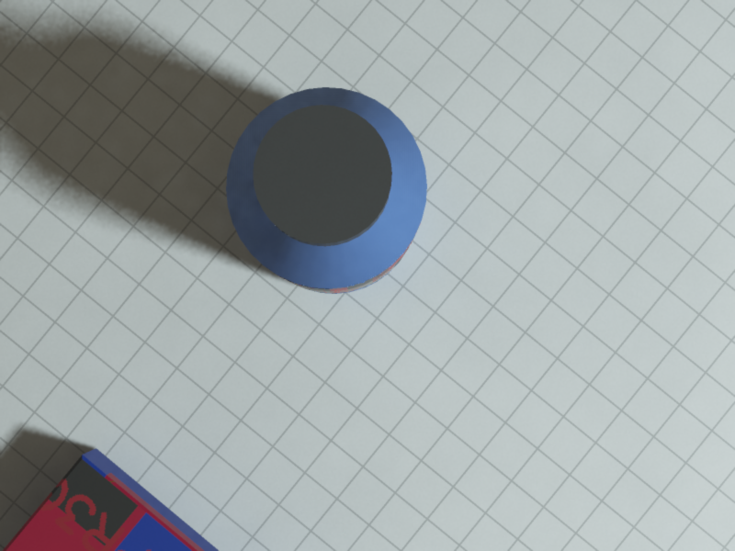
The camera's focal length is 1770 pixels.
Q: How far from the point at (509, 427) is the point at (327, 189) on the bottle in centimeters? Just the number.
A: 14.3
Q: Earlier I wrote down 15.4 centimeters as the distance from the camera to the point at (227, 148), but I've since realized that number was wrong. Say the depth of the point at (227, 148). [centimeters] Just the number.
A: 50.3
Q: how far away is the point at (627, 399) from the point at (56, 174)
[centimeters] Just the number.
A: 17.4
